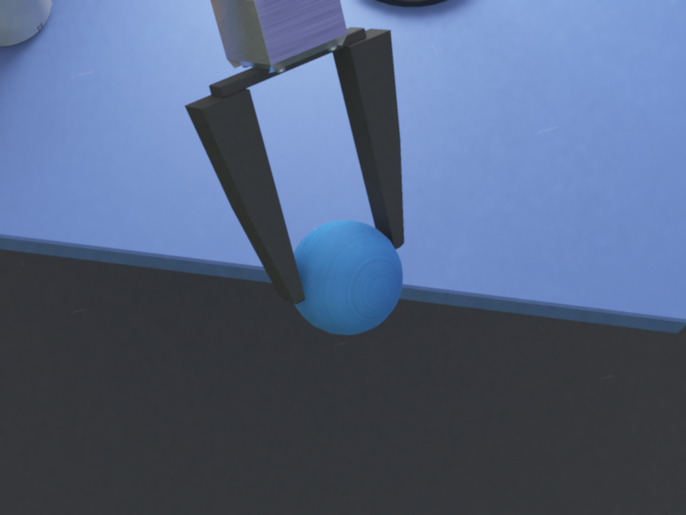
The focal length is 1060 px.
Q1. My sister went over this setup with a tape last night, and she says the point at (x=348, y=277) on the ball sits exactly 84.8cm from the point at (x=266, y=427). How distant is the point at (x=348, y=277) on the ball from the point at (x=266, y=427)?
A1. 84.8cm

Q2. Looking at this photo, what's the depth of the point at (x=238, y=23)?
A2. 53.9cm

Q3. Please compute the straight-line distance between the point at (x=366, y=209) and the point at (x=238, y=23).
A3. 27.2cm

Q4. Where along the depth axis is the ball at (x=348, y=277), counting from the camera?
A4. 58.4cm

